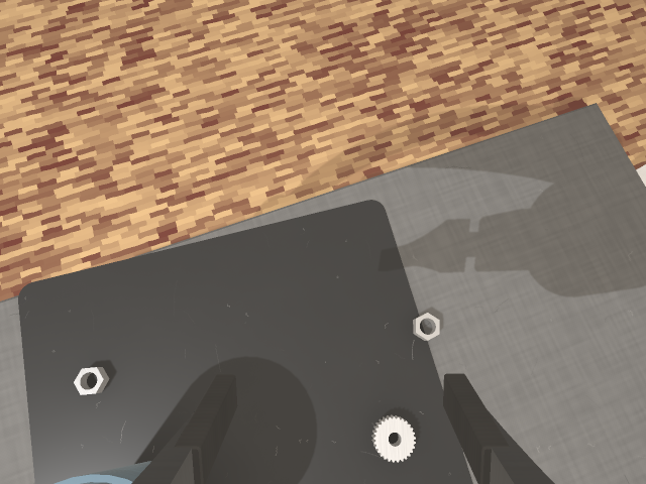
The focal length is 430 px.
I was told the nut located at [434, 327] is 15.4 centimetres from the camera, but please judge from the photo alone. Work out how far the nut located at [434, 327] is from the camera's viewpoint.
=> Roughly 29.3 centimetres from the viewpoint.
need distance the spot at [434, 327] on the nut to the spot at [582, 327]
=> They're about 10.6 centimetres apart.
